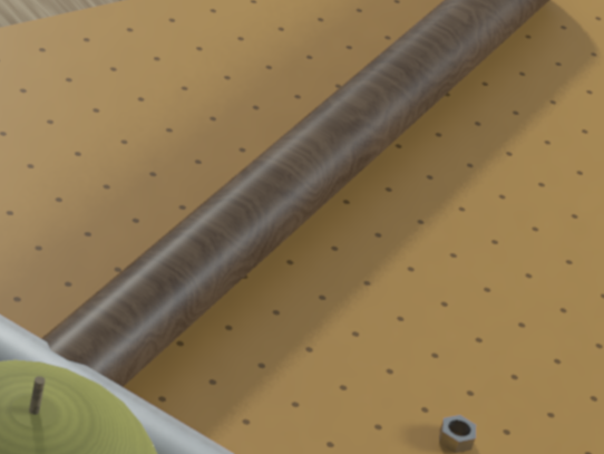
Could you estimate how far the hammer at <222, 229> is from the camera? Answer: 68 centimeters or so.
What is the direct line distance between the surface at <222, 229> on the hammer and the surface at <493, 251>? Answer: Around 10.3 centimeters, point to point.
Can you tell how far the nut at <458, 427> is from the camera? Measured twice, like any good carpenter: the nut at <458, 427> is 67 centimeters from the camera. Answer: 67 centimeters.
